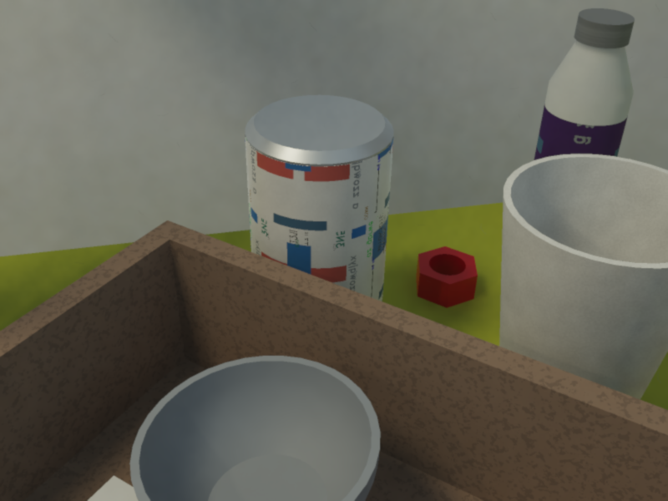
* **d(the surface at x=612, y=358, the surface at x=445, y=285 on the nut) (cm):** 12.4
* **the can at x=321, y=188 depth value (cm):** 31
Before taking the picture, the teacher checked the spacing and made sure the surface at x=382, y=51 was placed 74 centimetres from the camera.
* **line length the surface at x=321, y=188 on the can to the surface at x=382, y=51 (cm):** 46.6
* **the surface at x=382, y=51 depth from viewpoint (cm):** 74
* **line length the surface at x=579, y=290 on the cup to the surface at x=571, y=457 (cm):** 6.1
